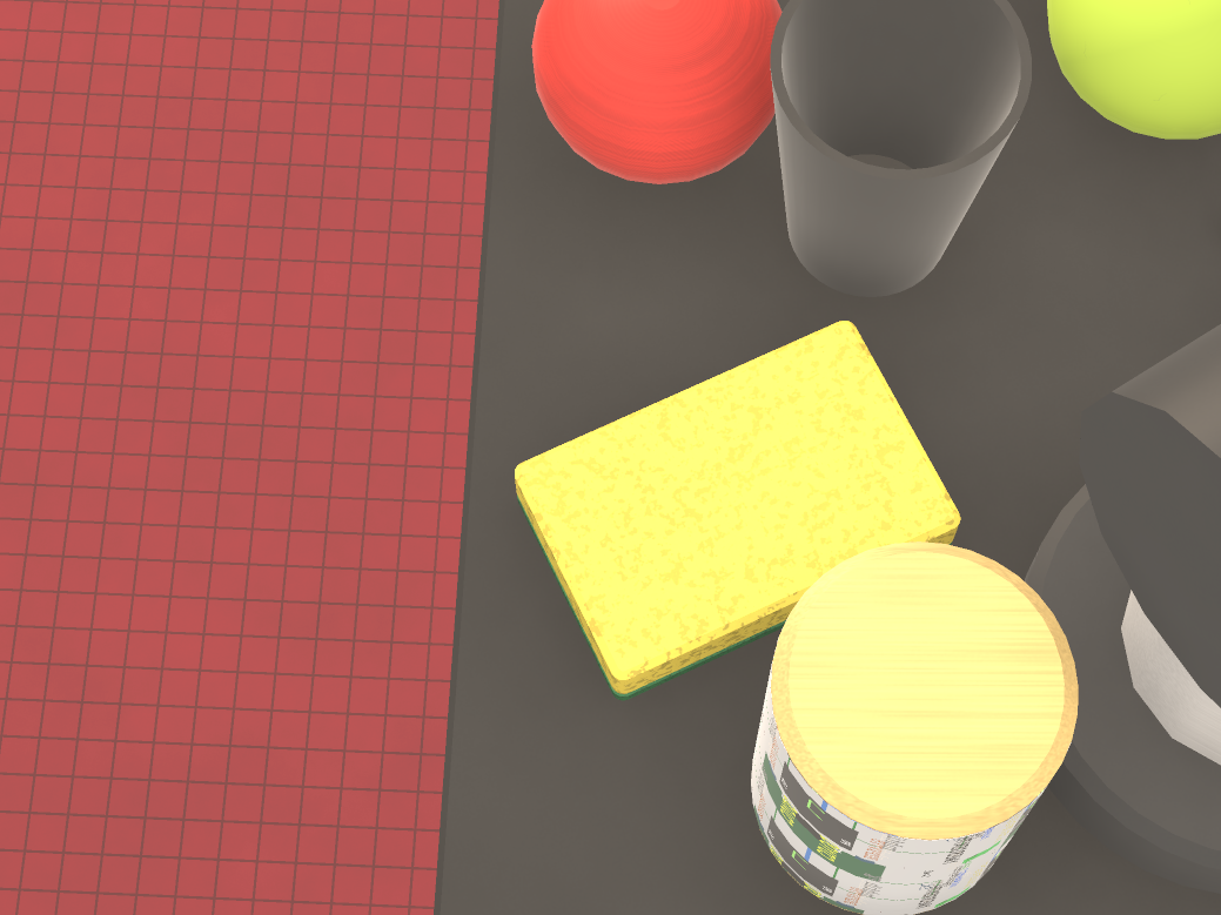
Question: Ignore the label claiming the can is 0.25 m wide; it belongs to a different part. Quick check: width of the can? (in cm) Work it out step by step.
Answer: Depth ≈ 59.6 cm
Edges: (777, 642), (1029, 811)
Size in pixels = sqrt((1029 - 777)^2 + (811 - 642)^2) = 303 px
Focal length ≈ 2500 px
Real size = depth * size in pixels / focal length = 59.6 * 303 / 2500 = 7.2 cm
